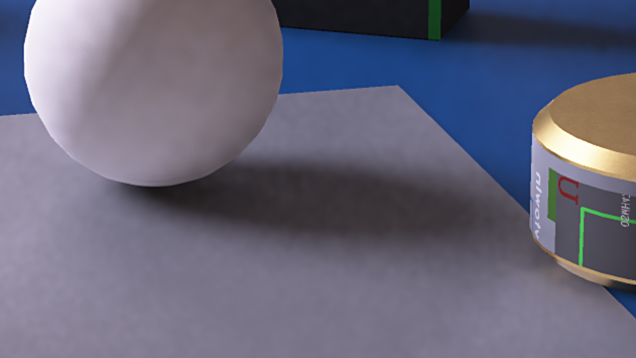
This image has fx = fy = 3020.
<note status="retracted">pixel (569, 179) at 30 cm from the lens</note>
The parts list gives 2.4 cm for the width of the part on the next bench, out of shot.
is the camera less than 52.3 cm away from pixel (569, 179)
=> no
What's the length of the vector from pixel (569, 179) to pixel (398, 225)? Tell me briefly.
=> Roughly 6.2 cm in a straight line.
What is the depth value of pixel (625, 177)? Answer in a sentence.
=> Pixel (625, 177) sits about 72.2 cm away.
